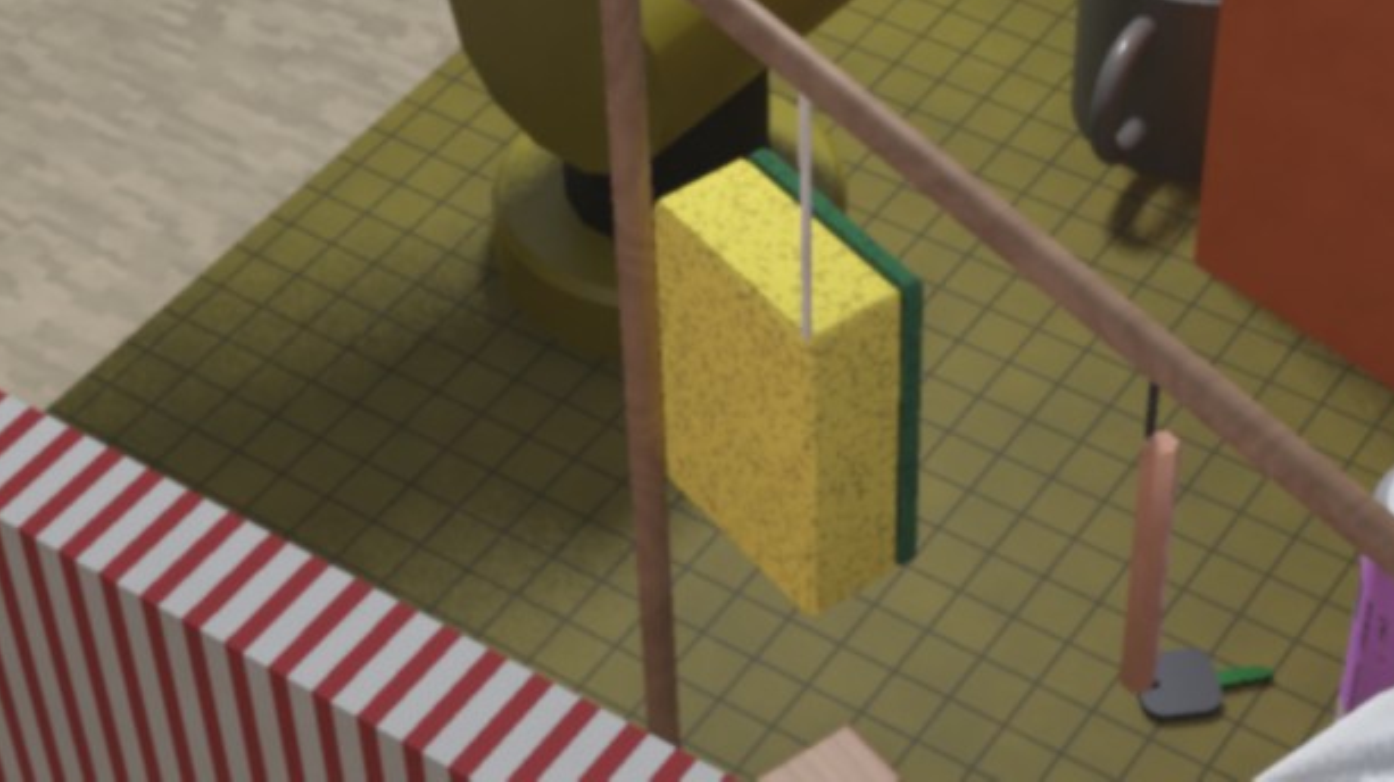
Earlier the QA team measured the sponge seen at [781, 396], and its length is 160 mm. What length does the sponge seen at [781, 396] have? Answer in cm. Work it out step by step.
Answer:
Real size ≈ 16.0 cm (given)
Answer: 16.0 cm
